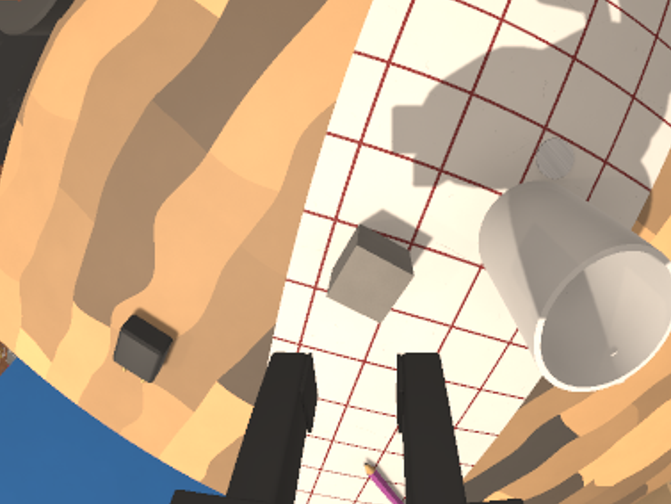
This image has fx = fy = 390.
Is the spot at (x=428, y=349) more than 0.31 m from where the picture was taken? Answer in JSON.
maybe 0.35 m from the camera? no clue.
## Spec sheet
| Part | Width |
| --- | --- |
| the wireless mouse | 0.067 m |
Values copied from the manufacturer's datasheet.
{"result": false}
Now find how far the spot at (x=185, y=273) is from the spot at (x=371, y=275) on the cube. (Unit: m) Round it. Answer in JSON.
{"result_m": 0.13}
